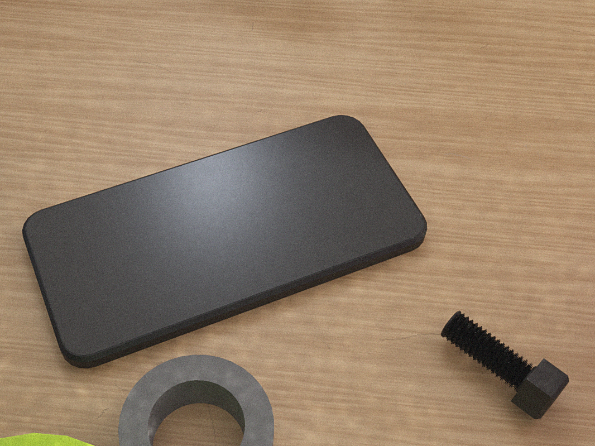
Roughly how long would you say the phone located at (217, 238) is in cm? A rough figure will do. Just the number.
15
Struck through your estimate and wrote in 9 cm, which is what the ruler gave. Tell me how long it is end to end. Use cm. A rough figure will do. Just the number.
9
